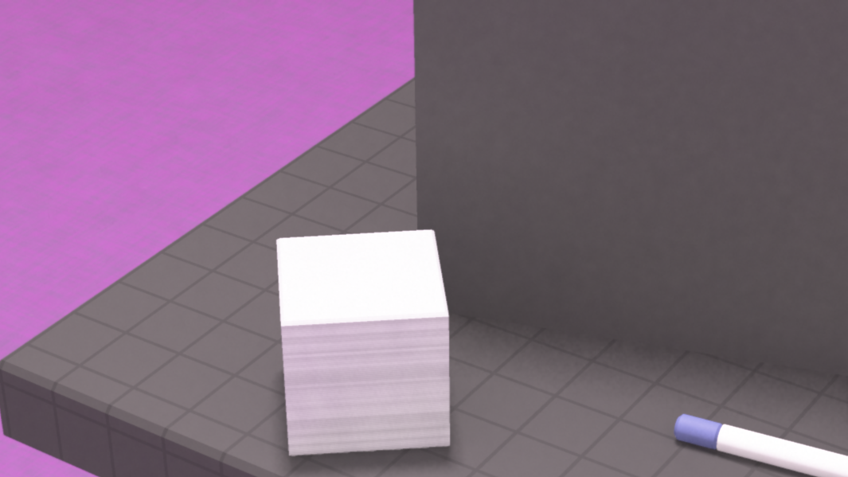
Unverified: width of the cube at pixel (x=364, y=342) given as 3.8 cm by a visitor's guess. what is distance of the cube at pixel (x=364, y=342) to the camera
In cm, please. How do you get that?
True span: about 4.5 cm
Edge pixels: (283, 347), (448, 337)
Span in pixels = sqrt((448 - 283)^2 + (347 - 337)^2) = 165 px
Focal length: about 2110 px
Depth = focal length * true span / span in pixels = 2110 * 4.5 / 165 = 57.5 cm
